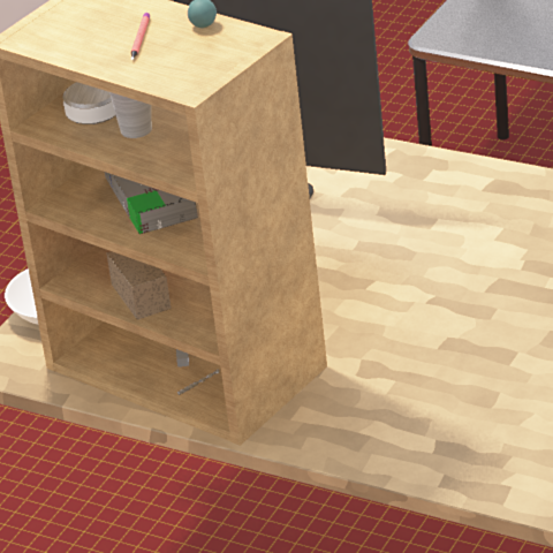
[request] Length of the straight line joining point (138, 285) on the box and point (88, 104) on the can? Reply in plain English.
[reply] The segment joining point (138, 285) on the box and point (88, 104) on the can has a length of 0.29 m.
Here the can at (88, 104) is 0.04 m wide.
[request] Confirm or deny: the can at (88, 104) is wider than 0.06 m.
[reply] No.
